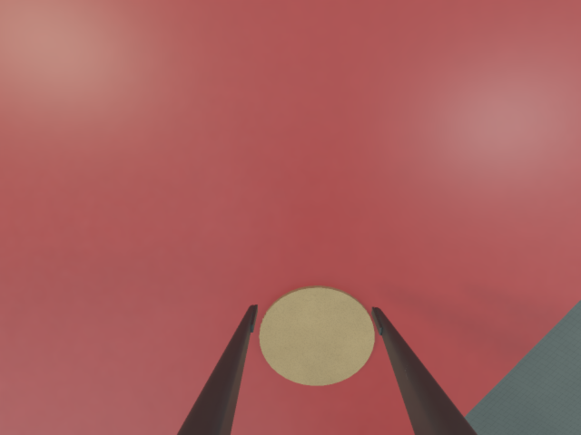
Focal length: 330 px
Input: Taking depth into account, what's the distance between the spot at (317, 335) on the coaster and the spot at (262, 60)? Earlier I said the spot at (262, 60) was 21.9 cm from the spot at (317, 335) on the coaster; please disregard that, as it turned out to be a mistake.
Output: 22.9 cm
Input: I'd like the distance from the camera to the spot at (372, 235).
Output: 26.9 cm
